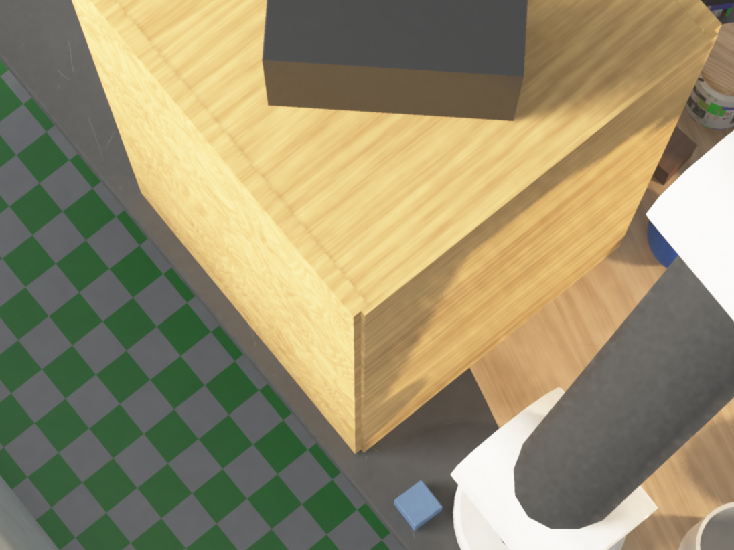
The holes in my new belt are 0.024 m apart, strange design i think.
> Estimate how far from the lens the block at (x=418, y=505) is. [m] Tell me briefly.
1.81 m, roughly.
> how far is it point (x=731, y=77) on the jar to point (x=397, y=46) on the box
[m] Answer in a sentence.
They're about 0.61 m apart.
